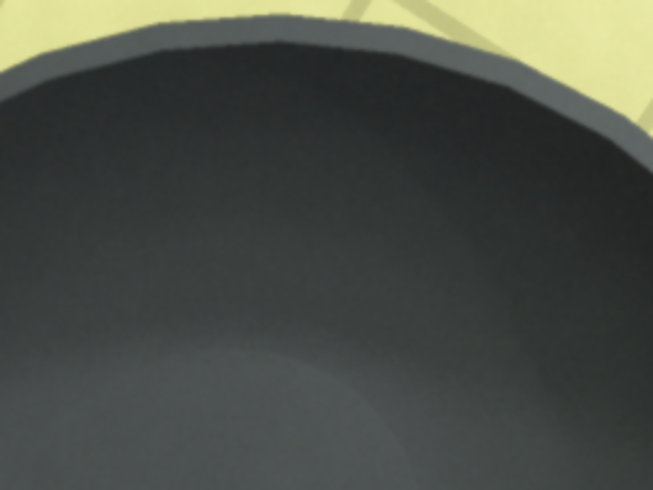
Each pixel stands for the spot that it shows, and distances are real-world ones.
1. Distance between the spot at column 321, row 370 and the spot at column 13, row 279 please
0.049 m.
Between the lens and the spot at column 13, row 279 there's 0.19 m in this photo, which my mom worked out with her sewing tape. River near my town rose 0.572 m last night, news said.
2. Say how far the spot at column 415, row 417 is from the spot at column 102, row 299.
0.054 m.
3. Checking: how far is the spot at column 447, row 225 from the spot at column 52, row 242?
0.058 m.
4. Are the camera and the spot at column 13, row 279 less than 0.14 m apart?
No.
